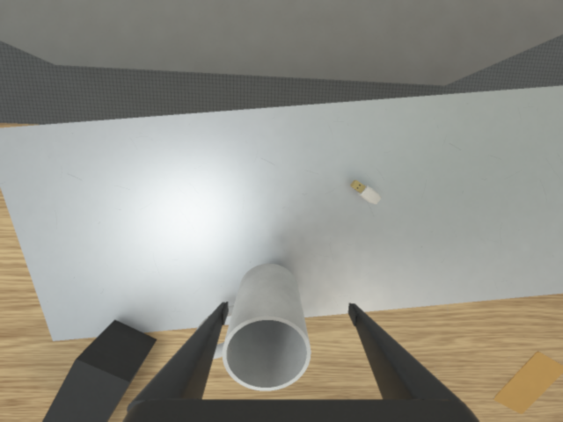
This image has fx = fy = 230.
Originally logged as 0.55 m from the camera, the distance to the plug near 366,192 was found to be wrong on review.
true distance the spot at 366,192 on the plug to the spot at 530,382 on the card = 0.35 m.
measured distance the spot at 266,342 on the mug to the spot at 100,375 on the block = 0.15 m.
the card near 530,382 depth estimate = 0.3 m.
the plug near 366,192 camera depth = 0.23 m.
